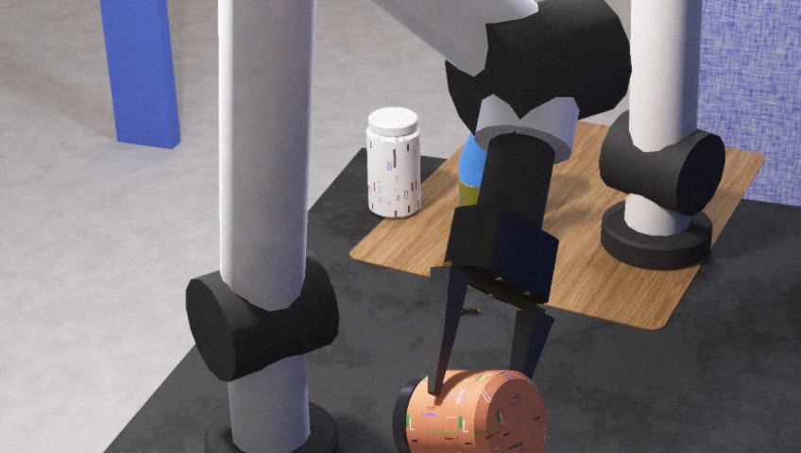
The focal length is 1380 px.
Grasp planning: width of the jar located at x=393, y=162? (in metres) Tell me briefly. Maybe 0.07 m.
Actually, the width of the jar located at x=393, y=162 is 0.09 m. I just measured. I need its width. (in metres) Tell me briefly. 0.09 m
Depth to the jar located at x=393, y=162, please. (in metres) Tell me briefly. 2.38 m from the camera.
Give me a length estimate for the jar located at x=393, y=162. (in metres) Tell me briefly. 0.19 m end to end.
